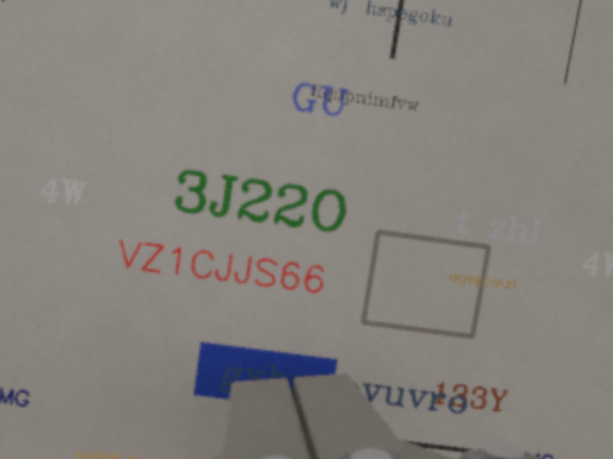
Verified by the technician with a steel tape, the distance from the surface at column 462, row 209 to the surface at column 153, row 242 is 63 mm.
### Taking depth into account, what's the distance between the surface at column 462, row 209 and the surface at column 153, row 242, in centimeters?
6.3

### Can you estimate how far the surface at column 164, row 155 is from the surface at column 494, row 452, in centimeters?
7.9

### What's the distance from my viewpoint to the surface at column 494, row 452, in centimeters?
9.8

